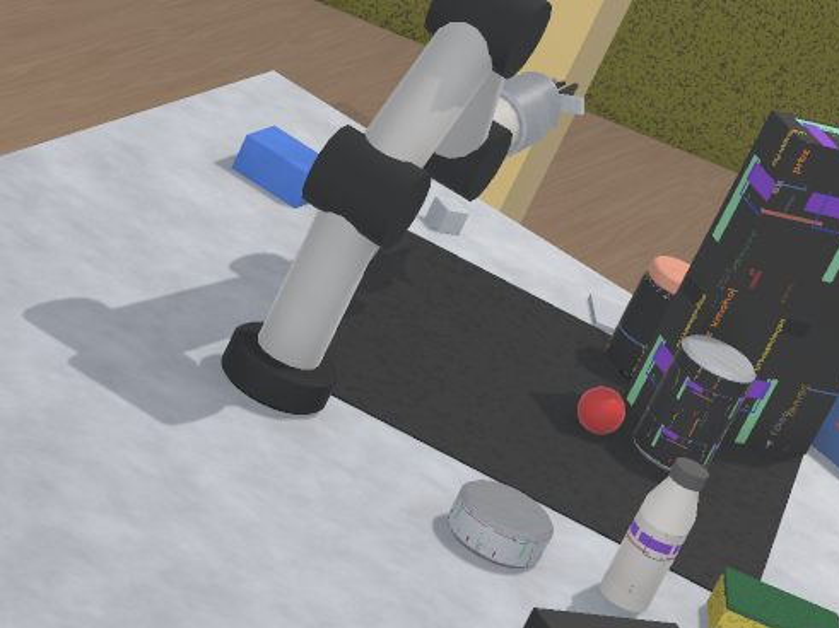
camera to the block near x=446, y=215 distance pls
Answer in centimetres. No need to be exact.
369
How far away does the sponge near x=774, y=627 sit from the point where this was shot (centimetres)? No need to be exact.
317
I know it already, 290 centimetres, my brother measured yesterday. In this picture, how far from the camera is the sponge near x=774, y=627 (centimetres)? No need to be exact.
290
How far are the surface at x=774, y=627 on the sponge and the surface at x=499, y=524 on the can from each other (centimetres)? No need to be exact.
23
